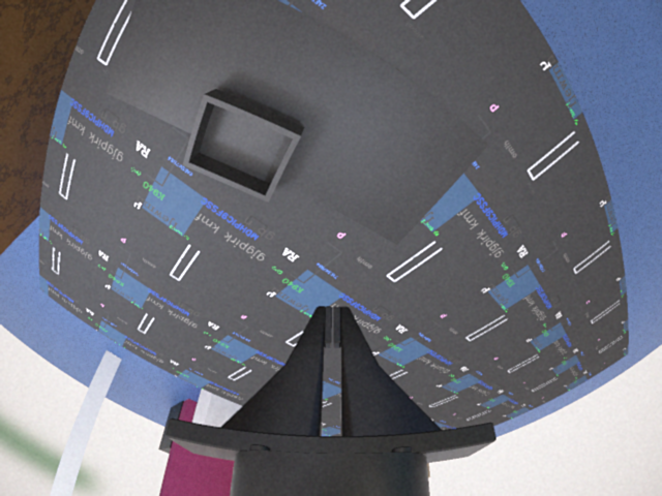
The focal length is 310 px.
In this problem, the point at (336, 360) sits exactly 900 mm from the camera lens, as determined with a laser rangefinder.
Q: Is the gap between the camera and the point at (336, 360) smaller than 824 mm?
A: no
